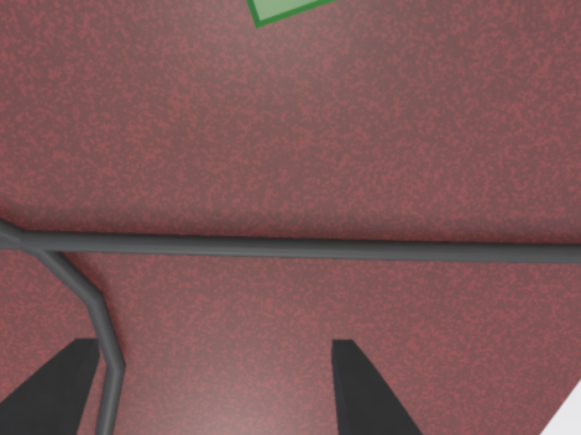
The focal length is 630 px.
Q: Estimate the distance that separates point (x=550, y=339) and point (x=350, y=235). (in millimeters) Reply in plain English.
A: Somewhere around 81mm.
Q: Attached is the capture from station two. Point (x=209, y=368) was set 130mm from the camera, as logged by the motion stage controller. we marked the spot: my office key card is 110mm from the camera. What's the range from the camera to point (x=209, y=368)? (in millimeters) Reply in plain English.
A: 130mm, going by the figure you gave.
